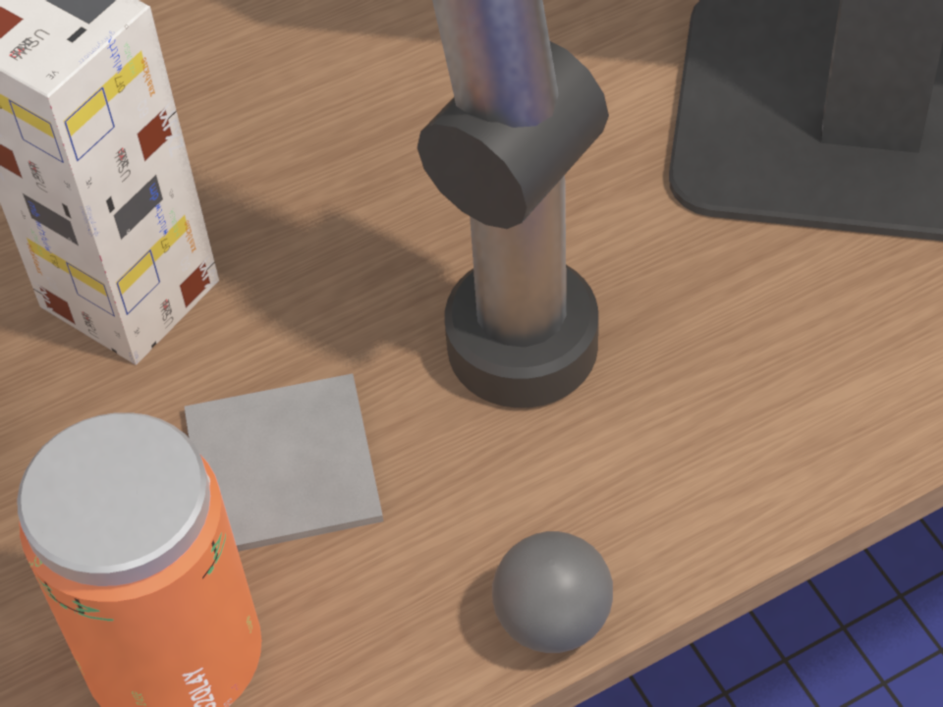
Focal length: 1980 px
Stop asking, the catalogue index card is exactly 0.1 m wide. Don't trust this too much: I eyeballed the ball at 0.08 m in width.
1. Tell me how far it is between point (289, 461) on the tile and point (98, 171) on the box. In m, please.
About 0.17 m, straight-line.
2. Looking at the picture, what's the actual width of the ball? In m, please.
The ball: about 0.06 m.
